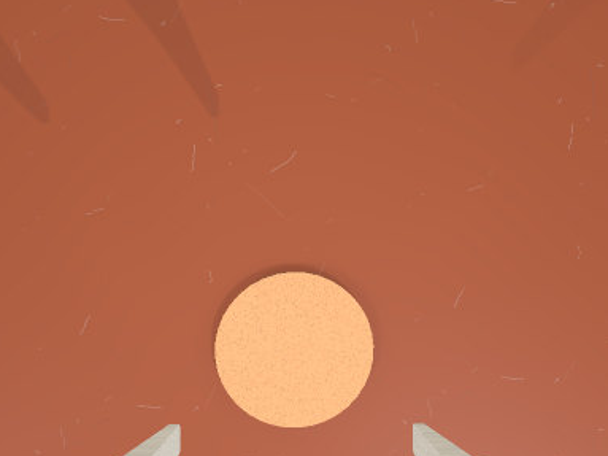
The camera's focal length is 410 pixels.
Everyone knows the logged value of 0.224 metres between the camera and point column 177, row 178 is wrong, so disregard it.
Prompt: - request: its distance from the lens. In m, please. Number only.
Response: 0.249

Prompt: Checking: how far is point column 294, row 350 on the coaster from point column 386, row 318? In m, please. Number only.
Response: 0.062

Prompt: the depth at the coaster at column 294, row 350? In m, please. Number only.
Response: 0.248

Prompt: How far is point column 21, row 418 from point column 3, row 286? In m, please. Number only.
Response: 0.083

